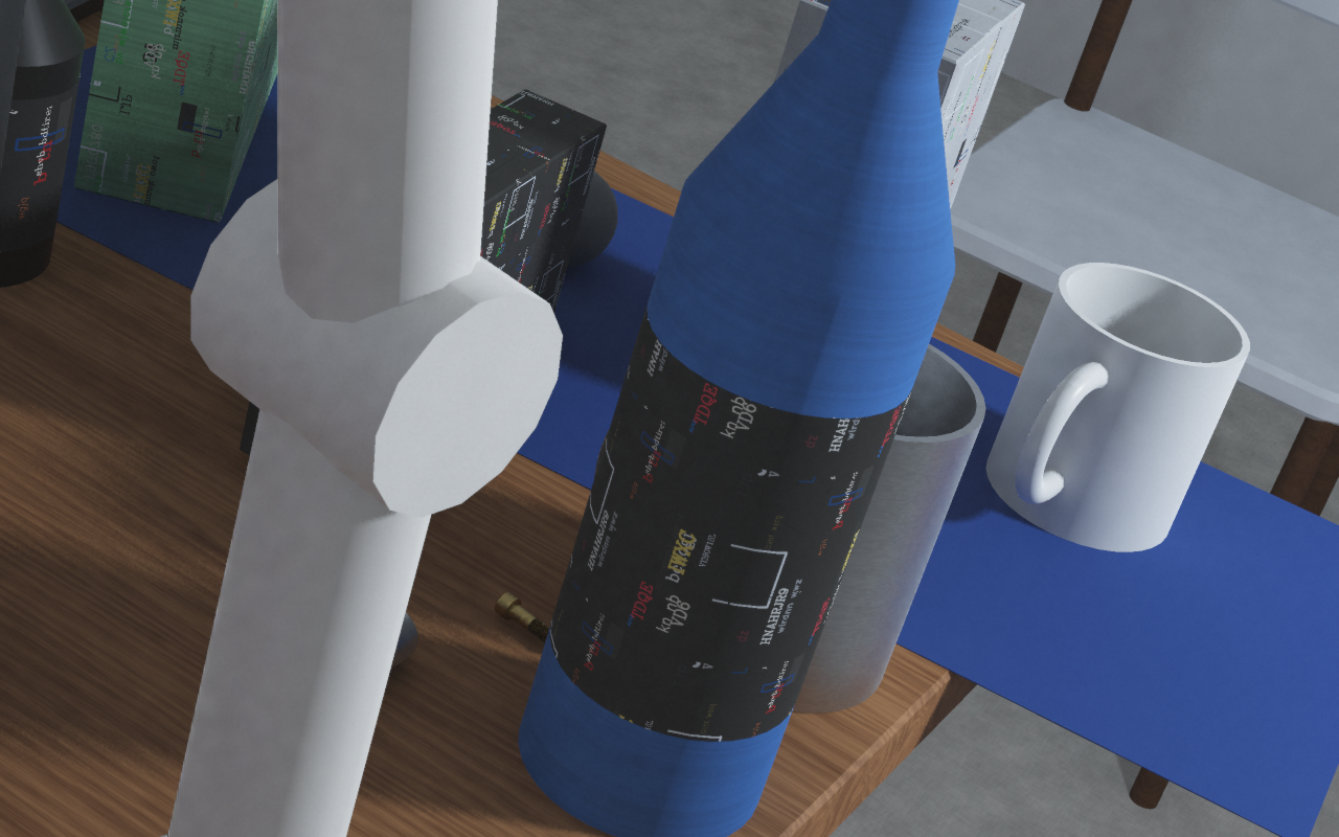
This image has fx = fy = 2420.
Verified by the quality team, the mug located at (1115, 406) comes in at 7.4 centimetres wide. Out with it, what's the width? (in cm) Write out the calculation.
True span = 7.4 cm (as stated)
Answer: 7.4 cm
